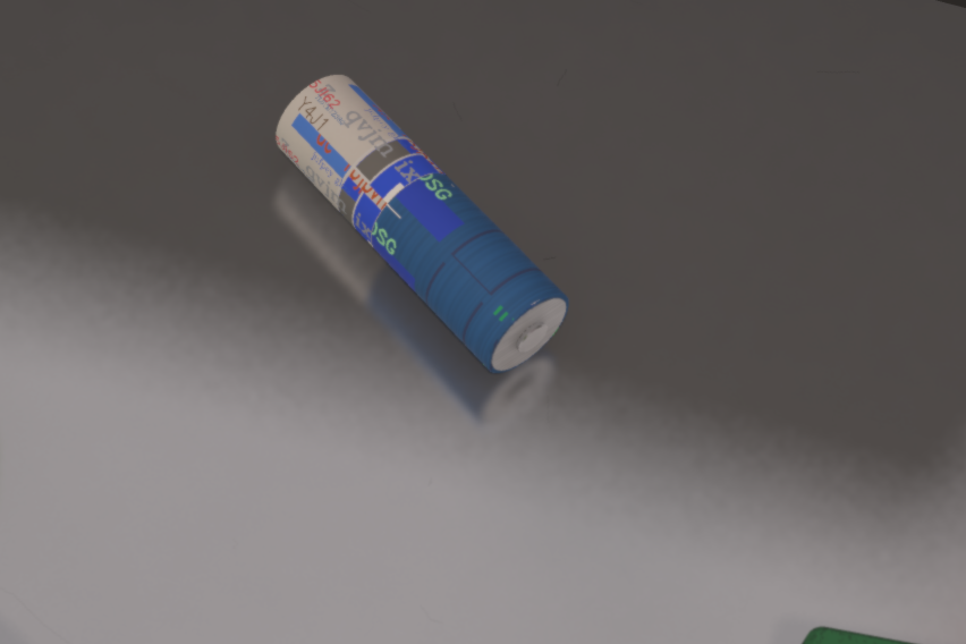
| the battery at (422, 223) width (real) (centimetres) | 2 |
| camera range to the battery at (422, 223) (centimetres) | 32.6 |
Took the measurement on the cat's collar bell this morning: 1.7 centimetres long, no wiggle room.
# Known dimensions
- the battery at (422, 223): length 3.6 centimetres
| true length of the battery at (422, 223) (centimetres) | 3.6 |
